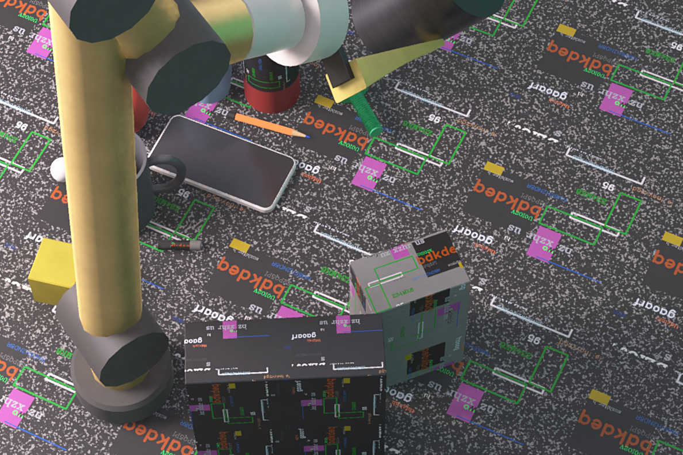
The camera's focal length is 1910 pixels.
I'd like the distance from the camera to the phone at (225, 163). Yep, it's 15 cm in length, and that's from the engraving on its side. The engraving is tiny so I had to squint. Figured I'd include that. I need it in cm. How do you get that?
Actual size = 15.0 cm (from the question)
Endpoints: (158, 139), (285, 187)
Apparent size = sqrt((285 - 158)**2 + (187 - 139)**2) = 136 px
Depth = focal length * actual size / apparent size = 1910 * 15.0 / 136 = 210.7 cm
